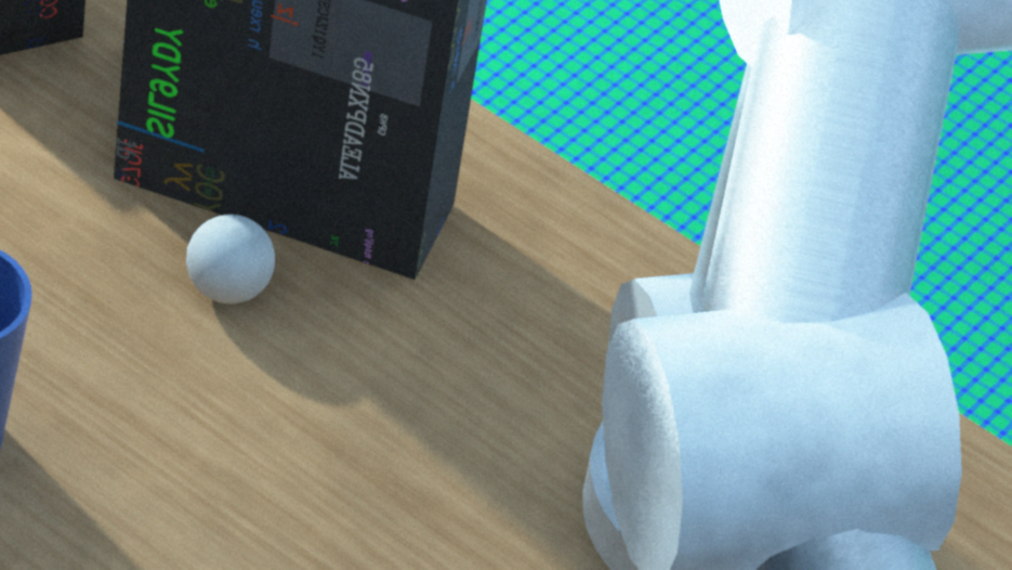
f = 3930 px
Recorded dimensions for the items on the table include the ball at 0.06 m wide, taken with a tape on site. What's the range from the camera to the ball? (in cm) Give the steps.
Actual size = 6.0 cm (as stated)
Edge pixels: (186, 258), (274, 258)
Apparent size = 274 - 186 = 88 px
Depth = focal length * actual size / apparent size = 3930 * 6.0 / 88 = 268.0 cm
